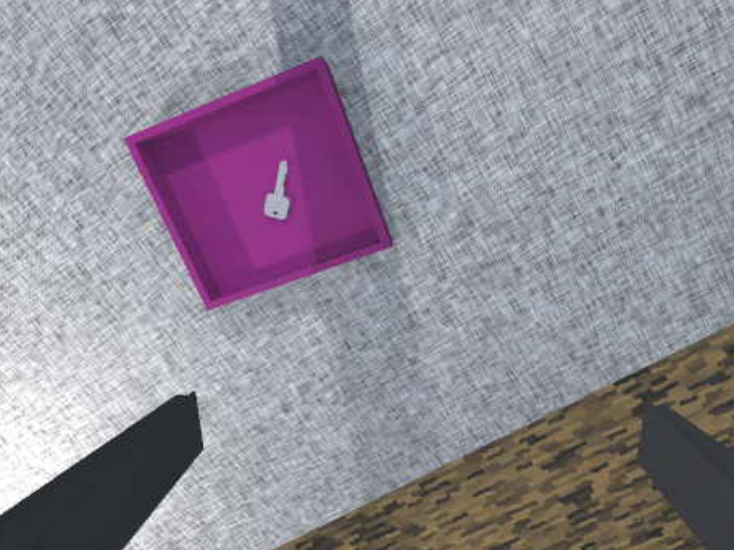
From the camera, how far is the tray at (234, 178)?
14.5 inches
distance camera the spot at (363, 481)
16.9 inches
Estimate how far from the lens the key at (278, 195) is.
14.3 inches
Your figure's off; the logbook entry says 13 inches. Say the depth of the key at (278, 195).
13 inches
